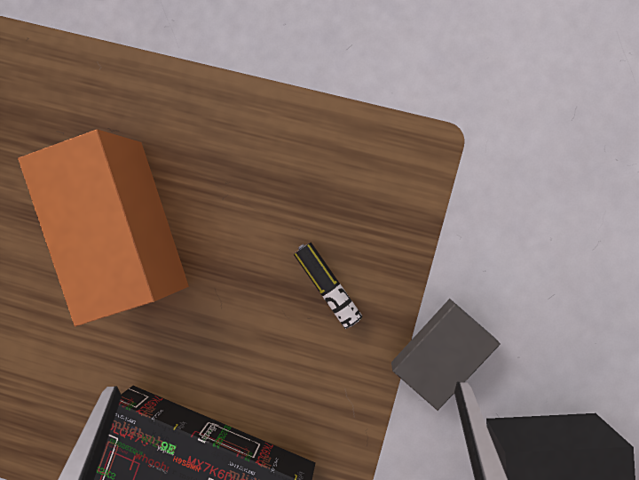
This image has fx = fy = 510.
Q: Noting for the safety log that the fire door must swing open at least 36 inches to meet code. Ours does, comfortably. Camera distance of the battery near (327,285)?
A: ~9.5 inches
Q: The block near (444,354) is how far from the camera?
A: ~9.2 inches
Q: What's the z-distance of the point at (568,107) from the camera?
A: ~9.3 inches
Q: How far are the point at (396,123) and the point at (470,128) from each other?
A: ~1.4 inches
